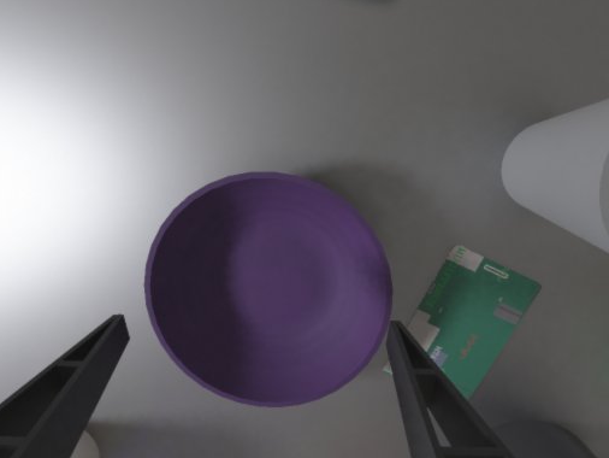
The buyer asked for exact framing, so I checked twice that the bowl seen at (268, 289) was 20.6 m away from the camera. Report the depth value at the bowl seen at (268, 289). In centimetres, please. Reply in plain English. Roughly 20.6 centimetres. The 20.6 m figure must have the wrong number or unit.
